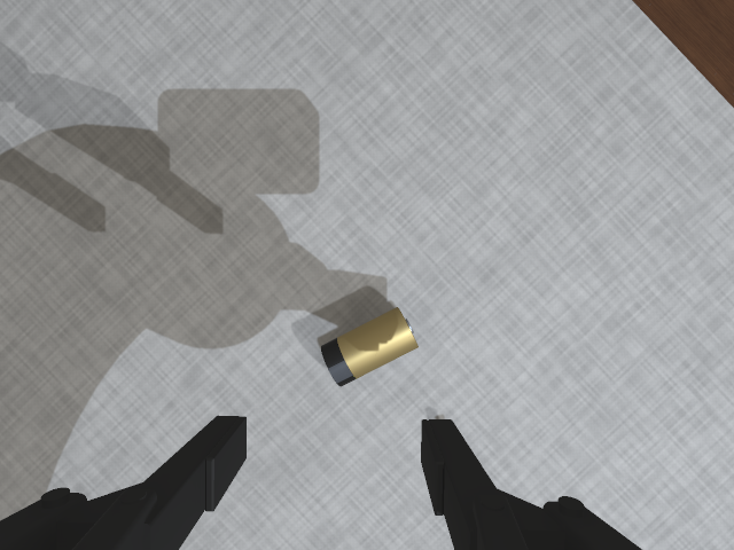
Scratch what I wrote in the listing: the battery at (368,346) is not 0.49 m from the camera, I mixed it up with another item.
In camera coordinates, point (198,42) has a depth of 0.244 m.
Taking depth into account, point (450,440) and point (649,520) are 0.225 m apart.
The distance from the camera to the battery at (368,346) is 0.22 m.
